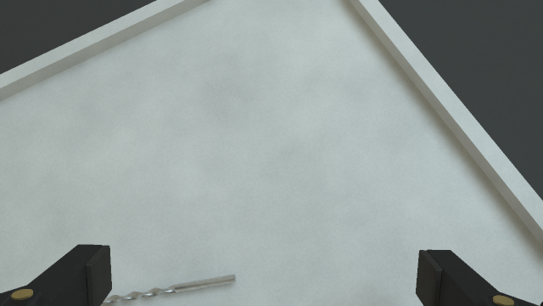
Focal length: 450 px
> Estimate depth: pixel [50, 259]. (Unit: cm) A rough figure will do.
19
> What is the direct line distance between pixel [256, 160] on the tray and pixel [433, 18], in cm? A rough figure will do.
12
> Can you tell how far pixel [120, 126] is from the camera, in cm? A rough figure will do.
21
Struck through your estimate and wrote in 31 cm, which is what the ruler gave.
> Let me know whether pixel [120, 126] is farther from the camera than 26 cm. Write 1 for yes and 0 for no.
1
